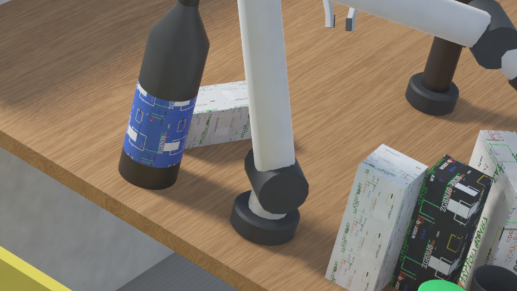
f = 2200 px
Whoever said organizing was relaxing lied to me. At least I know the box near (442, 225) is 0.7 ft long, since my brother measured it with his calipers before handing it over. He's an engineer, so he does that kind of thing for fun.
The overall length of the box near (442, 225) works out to 0.7 ft.
